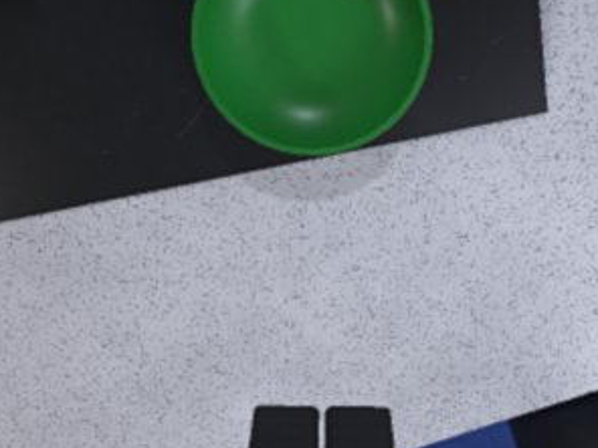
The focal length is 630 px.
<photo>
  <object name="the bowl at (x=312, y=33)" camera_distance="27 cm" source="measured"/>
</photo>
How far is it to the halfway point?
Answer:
13.5 cm
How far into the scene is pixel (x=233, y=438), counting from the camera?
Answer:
39 cm
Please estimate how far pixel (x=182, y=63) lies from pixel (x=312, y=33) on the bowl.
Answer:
6 cm
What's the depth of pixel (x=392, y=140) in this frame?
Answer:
29.5 cm
